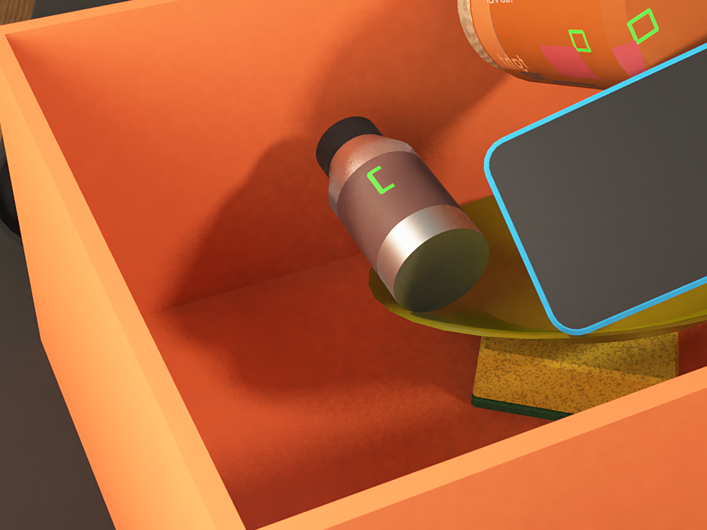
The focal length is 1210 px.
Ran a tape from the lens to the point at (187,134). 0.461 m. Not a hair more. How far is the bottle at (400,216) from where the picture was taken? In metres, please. approx. 0.409 m
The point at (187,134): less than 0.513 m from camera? yep
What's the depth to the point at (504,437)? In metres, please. approx. 0.471 m
